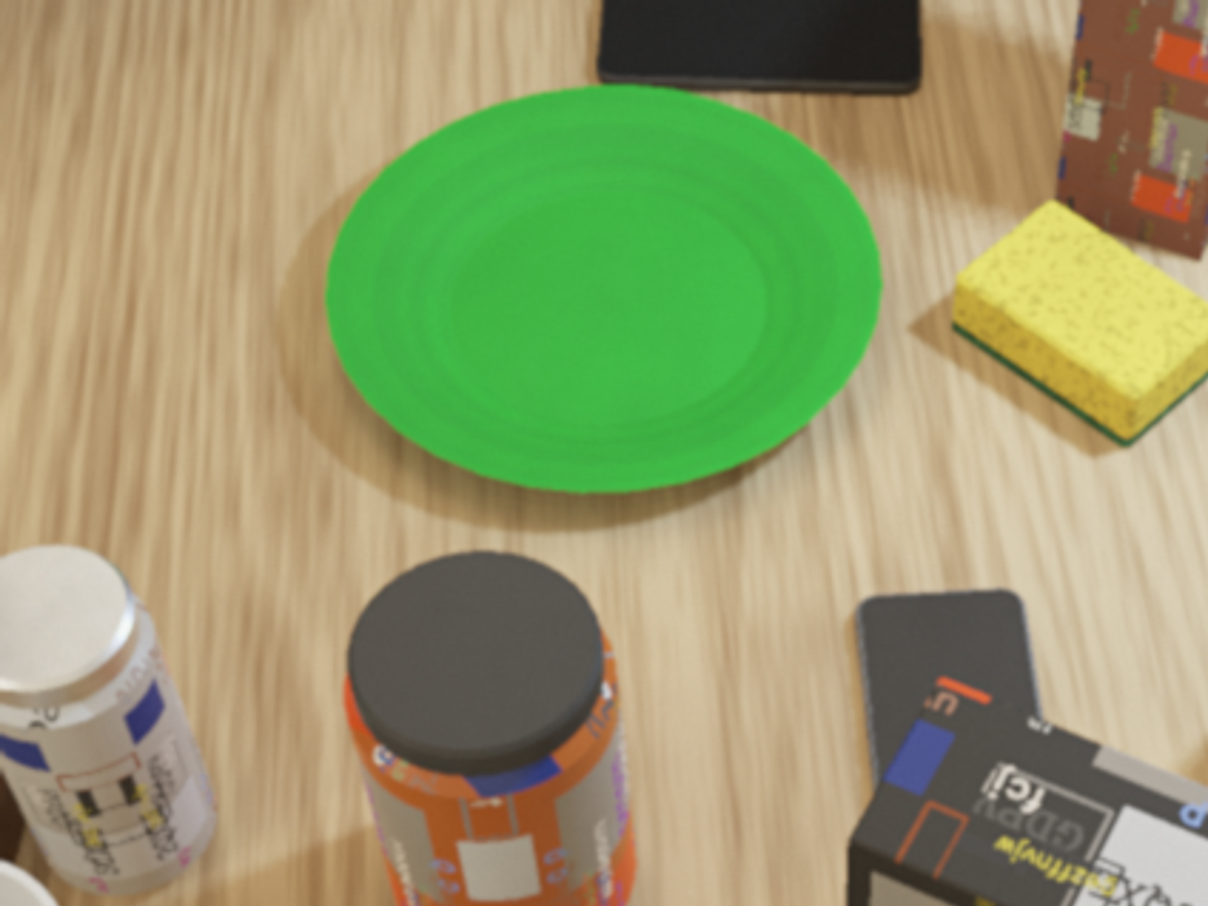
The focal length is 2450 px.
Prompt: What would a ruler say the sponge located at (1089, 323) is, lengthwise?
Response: about 10.4 cm

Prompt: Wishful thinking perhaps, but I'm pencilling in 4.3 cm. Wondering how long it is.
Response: about 10.4 cm

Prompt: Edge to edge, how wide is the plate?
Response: about 23.4 cm

